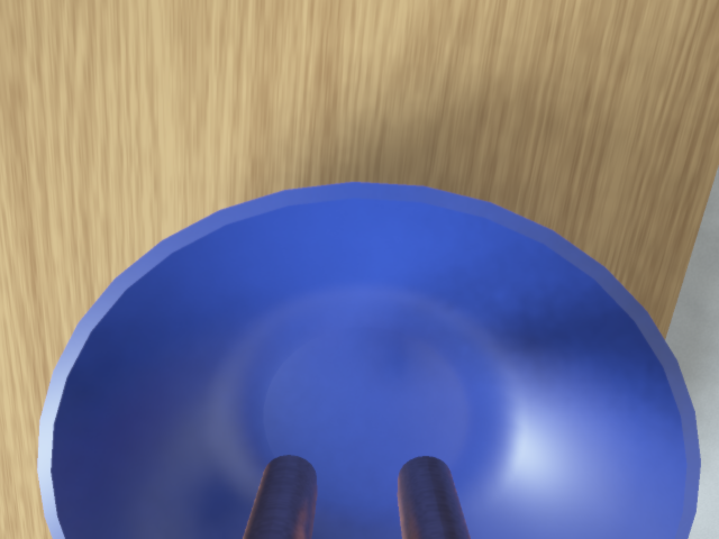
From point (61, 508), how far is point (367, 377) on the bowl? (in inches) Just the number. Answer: 3.2
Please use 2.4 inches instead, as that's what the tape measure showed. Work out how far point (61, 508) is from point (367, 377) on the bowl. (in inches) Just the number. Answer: 2.4
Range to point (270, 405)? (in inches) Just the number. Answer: 3.8
